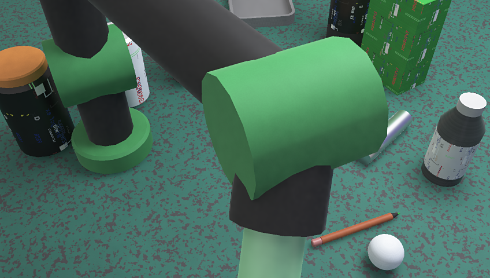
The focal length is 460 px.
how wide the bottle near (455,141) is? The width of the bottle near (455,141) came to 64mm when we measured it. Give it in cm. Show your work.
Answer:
True size = 6.4 cm (given)
So the width is 6.4 cm.
